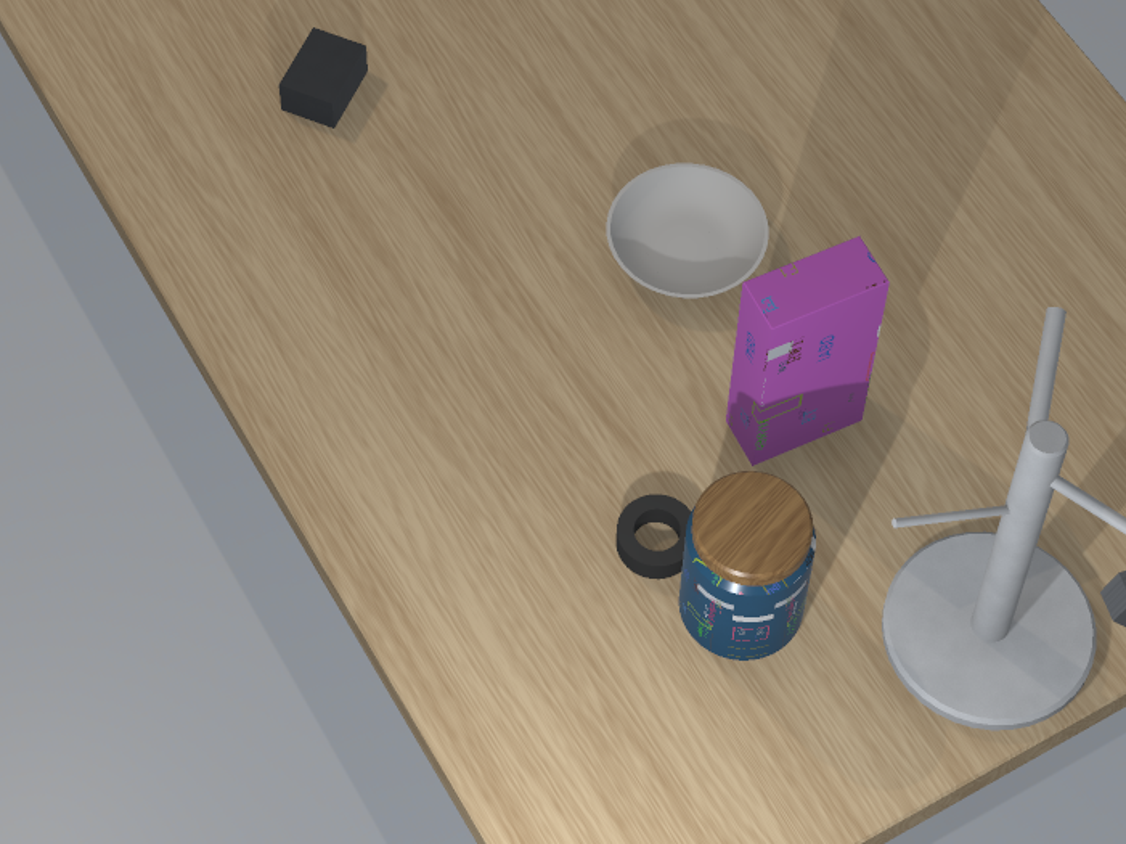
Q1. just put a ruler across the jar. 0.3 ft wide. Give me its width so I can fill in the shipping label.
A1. The stated value is 0.3 ft.

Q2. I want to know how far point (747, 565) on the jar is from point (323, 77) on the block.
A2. It comes to 2 ft.

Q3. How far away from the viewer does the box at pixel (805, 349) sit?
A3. 6.9 ft.

